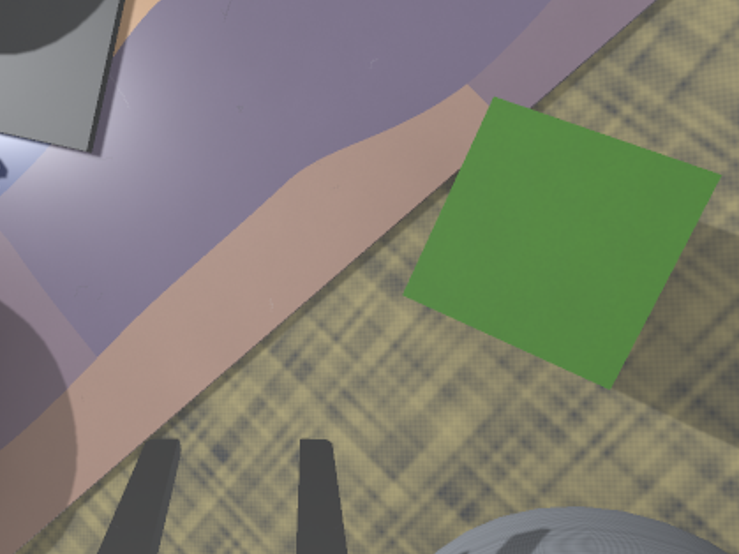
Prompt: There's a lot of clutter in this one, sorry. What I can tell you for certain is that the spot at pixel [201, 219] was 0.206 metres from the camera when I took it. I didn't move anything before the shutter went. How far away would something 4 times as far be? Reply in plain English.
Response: It works out to 0.824 metres.

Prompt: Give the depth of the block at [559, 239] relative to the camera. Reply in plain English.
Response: It's 0.137 metres away.

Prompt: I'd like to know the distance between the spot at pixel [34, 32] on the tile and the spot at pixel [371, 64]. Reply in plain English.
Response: I get 0.128 metres.

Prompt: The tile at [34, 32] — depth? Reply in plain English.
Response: The depth is 0.221 metres.

